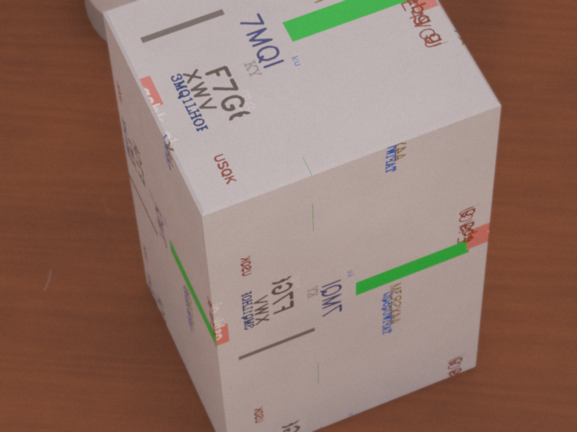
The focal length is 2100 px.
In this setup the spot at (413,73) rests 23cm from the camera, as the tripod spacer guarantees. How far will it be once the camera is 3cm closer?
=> It works out to 20cm.
